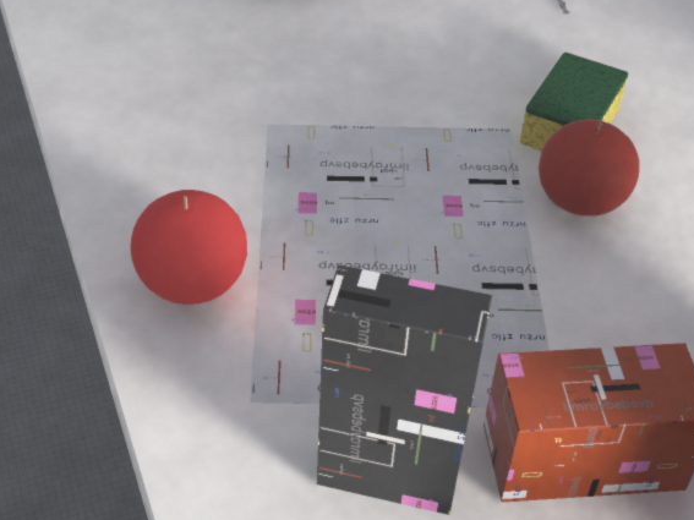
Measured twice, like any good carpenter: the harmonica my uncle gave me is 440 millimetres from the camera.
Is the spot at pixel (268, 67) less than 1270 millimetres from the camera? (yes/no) Yes
